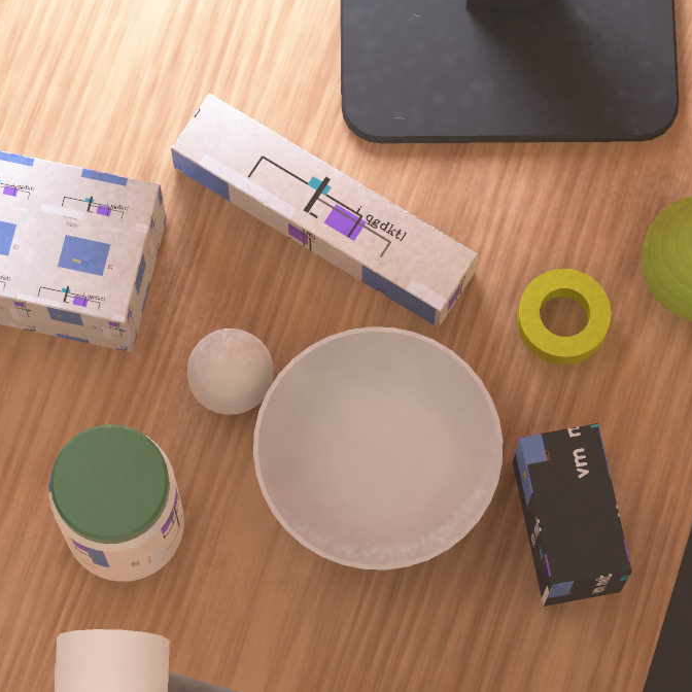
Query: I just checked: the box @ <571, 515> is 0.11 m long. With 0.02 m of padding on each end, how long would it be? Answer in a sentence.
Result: That comes to 0.15 m.
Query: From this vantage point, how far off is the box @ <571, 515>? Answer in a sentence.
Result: Seen from the camera, the box @ <571, 515> lies at a depth of 1.68 m.
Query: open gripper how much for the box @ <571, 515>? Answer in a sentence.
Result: The width across the box @ <571, 515> works out to 0.06 m.
